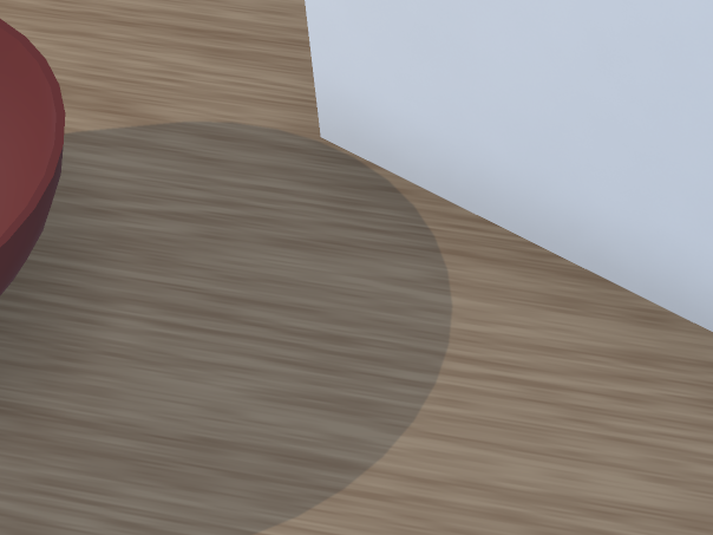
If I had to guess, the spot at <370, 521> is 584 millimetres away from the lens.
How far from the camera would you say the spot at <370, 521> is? roughly 593 millimetres
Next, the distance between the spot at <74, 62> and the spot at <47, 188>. roughly 152 millimetres
